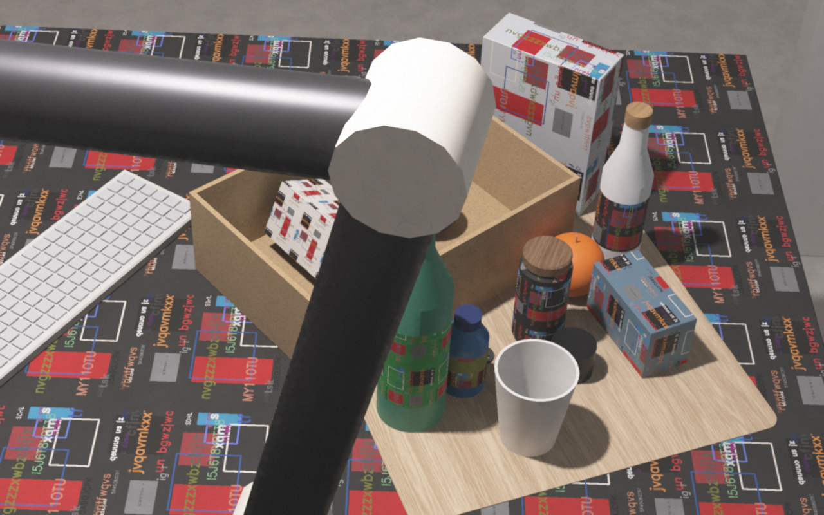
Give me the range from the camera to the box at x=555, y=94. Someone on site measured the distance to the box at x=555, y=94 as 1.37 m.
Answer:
1.37 m
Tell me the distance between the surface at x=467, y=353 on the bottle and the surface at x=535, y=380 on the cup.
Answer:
0.06 m
